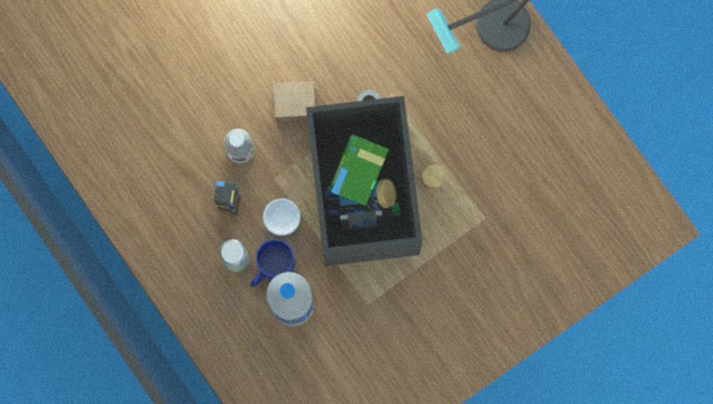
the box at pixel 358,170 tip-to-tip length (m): 0.12
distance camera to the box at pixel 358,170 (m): 4.02
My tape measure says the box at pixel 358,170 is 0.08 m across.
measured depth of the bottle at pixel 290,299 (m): 3.95
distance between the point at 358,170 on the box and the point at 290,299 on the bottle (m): 0.3
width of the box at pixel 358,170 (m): 0.08
